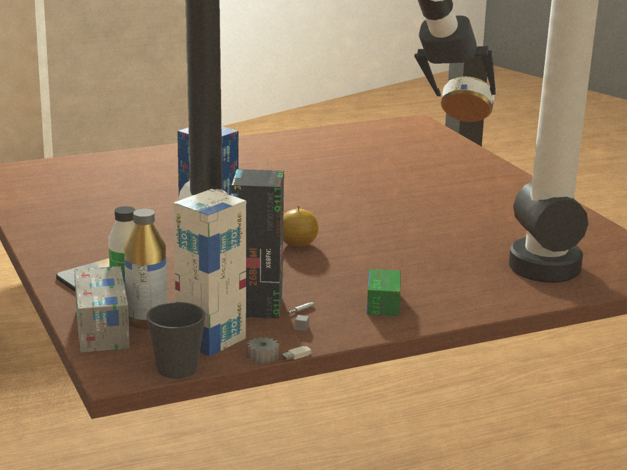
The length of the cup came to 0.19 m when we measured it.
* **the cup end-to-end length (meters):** 0.19
